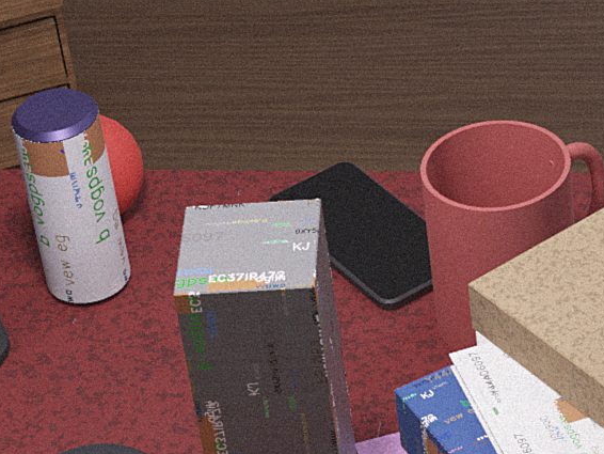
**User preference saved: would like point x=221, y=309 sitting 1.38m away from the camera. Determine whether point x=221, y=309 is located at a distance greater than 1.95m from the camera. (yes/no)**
no

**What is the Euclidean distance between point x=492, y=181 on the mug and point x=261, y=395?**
roughly 0.27m

